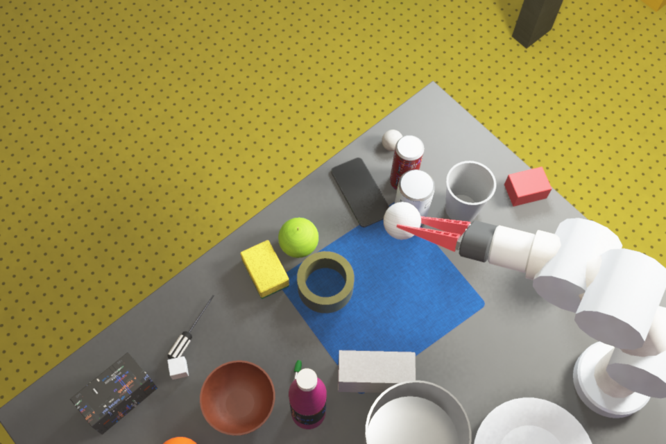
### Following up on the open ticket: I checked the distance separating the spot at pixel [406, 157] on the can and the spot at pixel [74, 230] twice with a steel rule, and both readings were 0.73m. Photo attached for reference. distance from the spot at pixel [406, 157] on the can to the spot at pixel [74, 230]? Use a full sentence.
The spot at pixel [406, 157] on the can and the spot at pixel [74, 230] are 0.73m apart.

